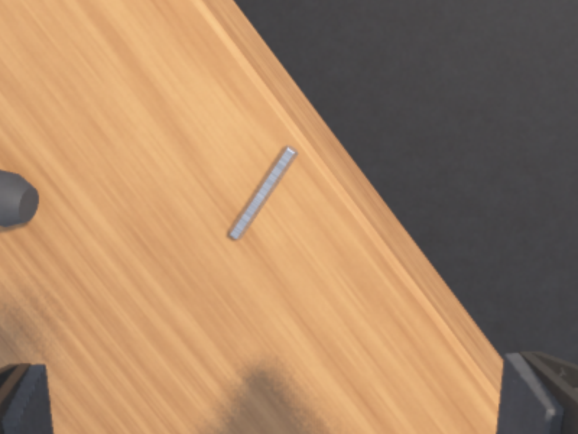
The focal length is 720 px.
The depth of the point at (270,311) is 23.5 cm.
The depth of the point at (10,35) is 22.5 cm.
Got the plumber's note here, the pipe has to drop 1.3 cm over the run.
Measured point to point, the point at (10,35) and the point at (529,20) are 71.5 cm apart.
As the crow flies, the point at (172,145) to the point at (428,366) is 10.5 cm.
